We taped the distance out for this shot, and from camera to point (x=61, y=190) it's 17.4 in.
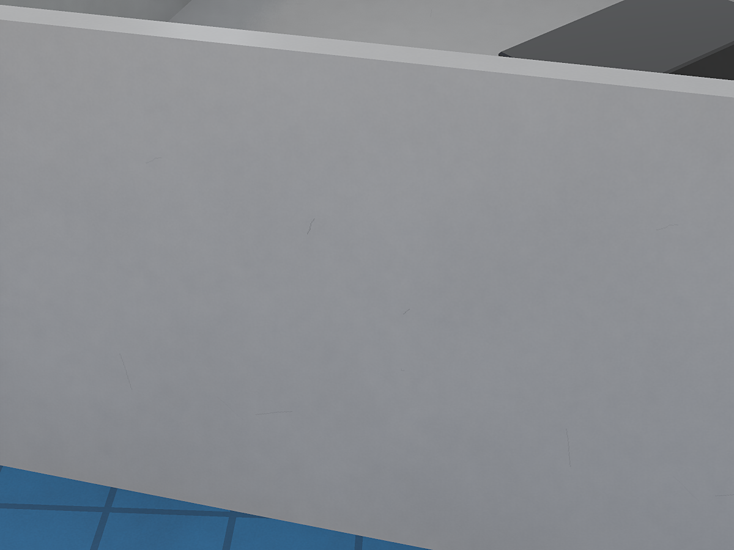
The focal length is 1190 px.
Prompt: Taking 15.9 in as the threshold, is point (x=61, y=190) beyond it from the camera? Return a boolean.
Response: True

